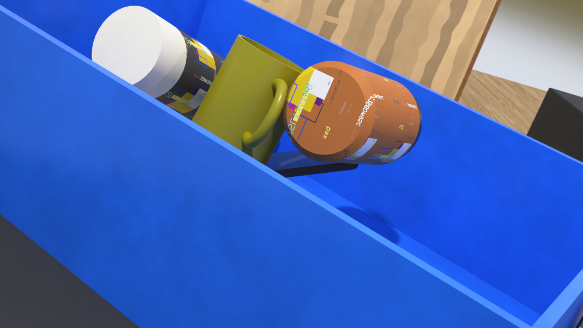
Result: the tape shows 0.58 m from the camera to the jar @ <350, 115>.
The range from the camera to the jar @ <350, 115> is 0.58 m.
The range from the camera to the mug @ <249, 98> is 0.63 m.
